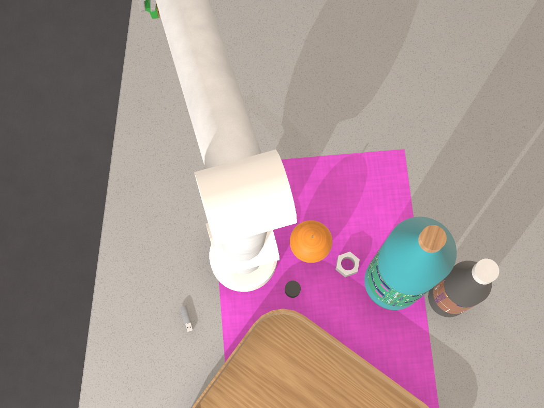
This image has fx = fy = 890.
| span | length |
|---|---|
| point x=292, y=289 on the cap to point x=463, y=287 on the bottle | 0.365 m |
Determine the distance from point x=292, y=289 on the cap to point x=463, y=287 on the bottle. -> It comes to 0.365 m.
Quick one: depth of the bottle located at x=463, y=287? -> The depth is 1.603 m.
